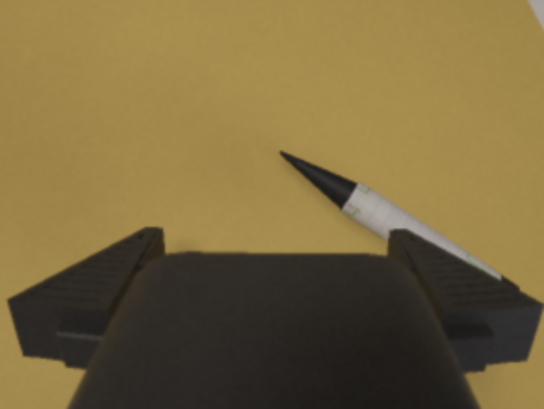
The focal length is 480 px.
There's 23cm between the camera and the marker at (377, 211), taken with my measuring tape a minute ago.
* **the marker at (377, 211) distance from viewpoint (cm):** 23
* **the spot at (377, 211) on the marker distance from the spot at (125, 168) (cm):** 13
